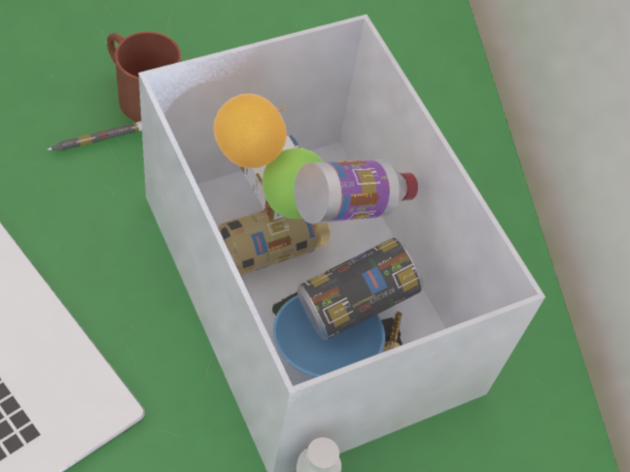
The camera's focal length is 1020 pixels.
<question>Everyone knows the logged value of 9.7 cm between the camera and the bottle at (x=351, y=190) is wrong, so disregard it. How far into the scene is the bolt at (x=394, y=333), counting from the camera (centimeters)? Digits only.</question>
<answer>112.7</answer>
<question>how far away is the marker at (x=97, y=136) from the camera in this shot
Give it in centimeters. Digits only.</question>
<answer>124.8</answer>
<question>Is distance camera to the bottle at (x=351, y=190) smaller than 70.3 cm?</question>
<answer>No</answer>
